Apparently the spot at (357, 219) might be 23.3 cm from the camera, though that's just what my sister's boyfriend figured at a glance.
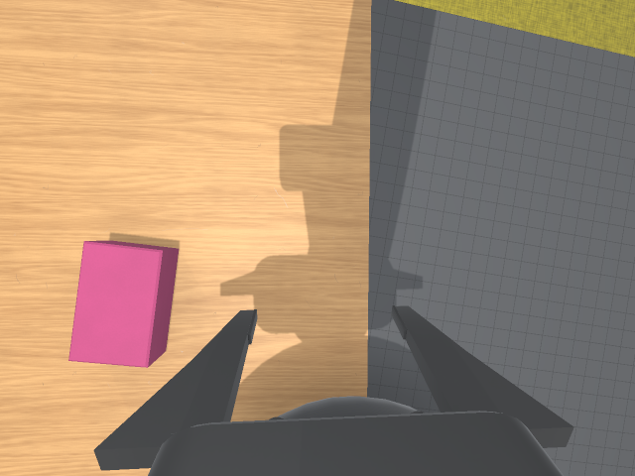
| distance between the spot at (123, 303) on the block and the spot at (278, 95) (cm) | 16.4 |
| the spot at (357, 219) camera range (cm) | 20.9 |
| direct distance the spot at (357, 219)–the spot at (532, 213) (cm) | 13.2 |
